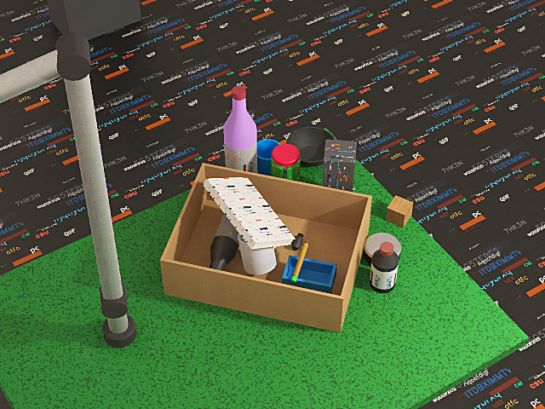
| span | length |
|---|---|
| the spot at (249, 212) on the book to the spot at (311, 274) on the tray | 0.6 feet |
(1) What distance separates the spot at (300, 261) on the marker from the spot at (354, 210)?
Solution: Straight line: 0.5 feet.
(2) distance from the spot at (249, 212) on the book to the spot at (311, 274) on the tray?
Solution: I get 0.6 feet.
